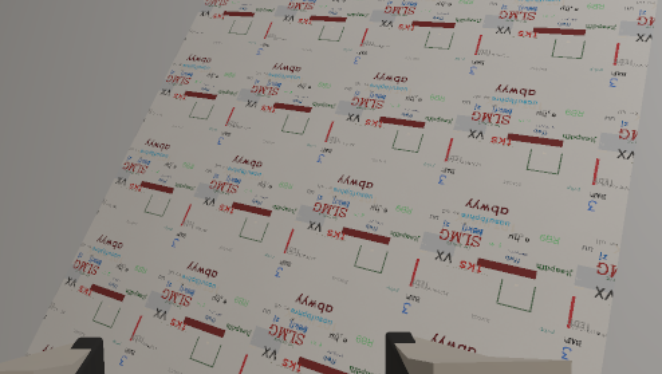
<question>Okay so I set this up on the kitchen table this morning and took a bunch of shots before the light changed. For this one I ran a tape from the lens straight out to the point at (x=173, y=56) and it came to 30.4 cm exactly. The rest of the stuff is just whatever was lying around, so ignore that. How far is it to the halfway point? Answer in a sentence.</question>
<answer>It works out to 15.2 cm.</answer>
